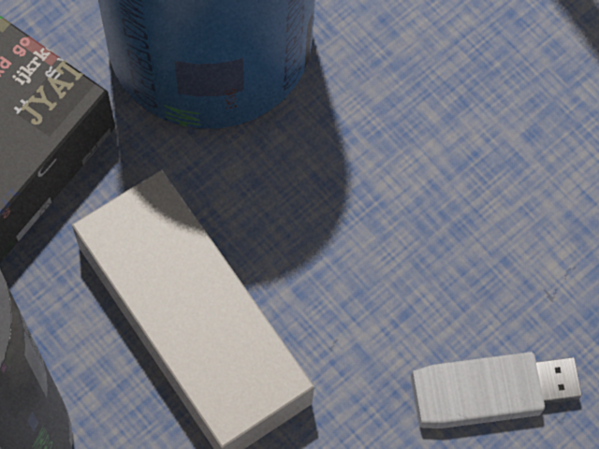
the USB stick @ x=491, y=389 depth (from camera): 472 mm
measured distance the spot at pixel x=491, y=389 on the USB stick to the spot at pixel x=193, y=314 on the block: 91 mm
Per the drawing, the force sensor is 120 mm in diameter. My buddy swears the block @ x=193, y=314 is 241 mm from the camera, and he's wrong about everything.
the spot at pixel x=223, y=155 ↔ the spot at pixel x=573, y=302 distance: 118 mm
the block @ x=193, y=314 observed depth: 463 mm
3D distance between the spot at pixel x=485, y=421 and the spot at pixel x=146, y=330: 104 mm
